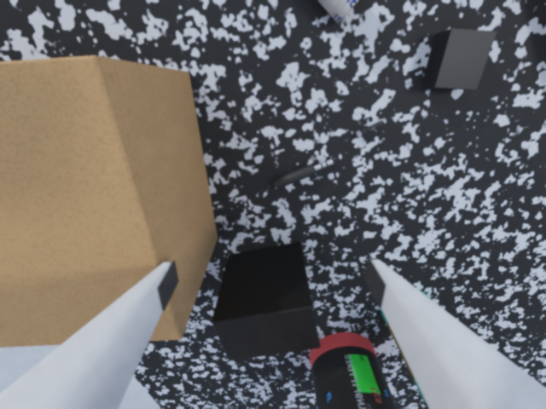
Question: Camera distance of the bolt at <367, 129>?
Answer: about 17.1 centimetres

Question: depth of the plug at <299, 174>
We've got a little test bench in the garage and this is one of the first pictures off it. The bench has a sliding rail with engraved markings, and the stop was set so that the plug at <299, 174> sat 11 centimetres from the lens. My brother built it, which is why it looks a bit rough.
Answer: 11 centimetres

